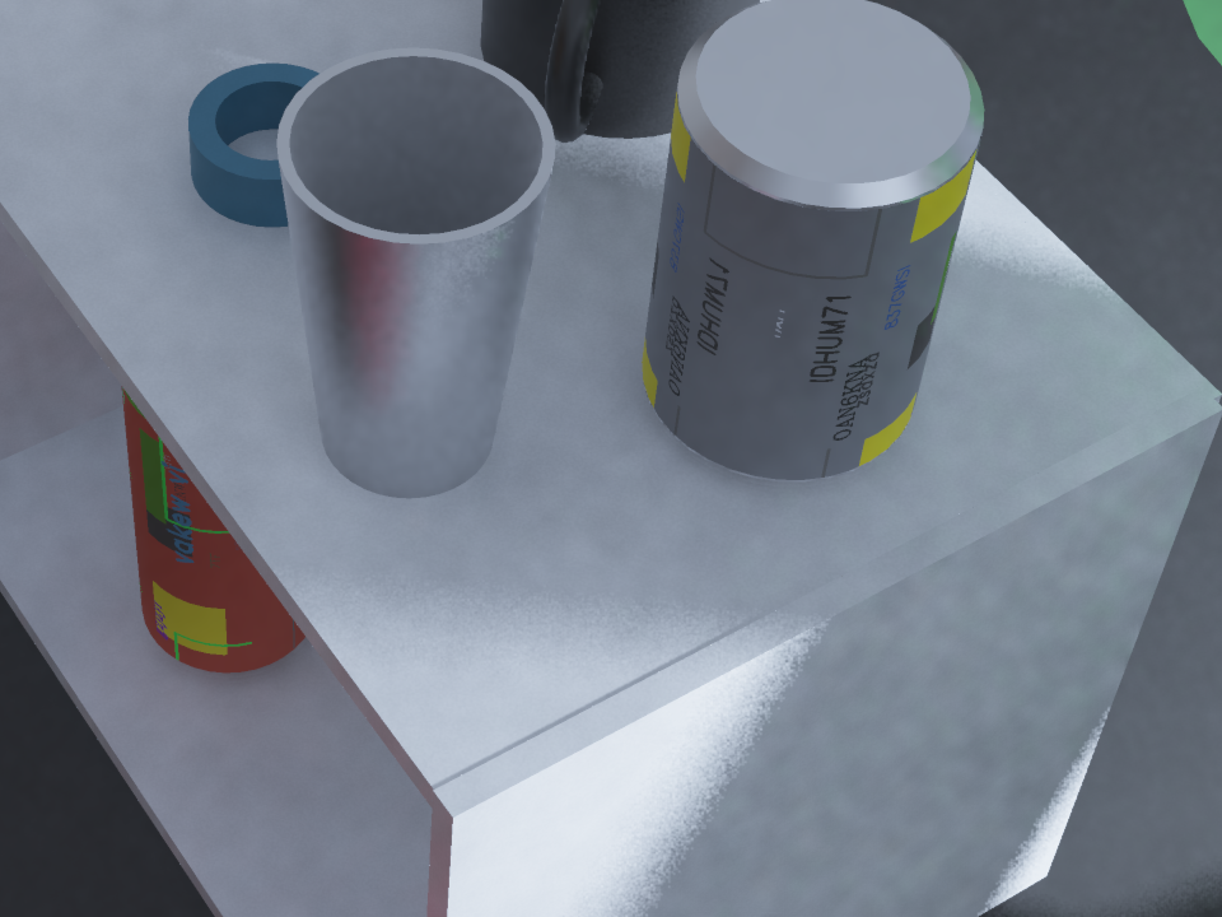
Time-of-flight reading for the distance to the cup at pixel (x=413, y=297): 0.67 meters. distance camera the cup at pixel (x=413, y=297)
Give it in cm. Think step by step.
Distance = 67.0 cm (as stated)
There's nothing to calculate: the depth is 67.0 cm.
